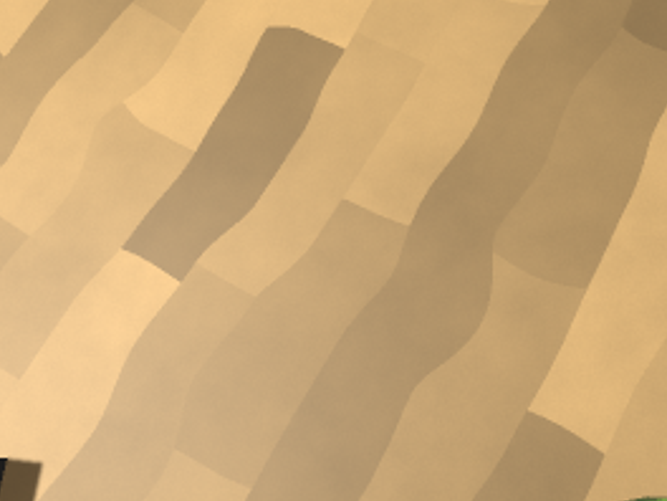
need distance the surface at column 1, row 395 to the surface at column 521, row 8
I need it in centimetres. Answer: 23.7 cm.
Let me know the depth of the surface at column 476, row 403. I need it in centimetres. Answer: 25.1 cm.
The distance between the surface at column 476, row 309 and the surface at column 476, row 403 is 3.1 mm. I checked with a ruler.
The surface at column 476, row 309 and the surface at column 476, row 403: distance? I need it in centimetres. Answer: I think there's been a mix-up: it looks like 3.1 cm, not 3.1 mm.
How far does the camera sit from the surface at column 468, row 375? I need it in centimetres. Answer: 25.4 cm.
